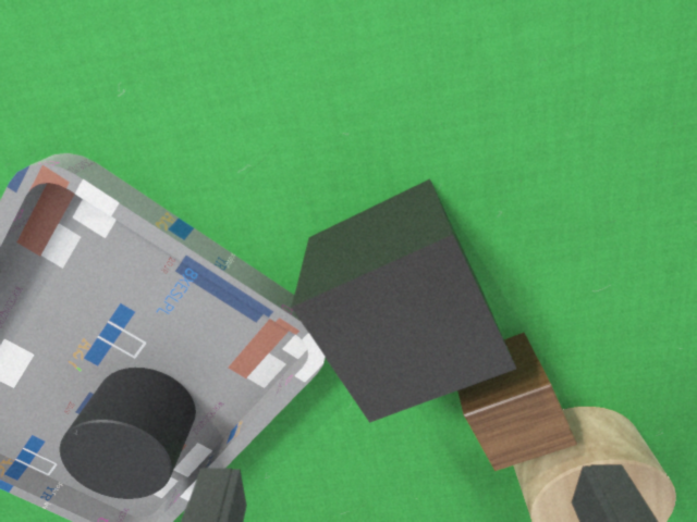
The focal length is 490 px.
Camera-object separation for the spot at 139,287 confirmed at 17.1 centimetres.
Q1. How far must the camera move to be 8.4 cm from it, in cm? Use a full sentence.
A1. That comes to 8.7 cm.

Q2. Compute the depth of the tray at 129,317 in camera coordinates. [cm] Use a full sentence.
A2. The depth of the tray at 129,317 is 17.7 cm.

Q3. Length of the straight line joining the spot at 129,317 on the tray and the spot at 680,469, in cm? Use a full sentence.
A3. Taking depth into account, the spot at 129,317 on the tray and the spot at 680,469 are 23.4 cm apart.

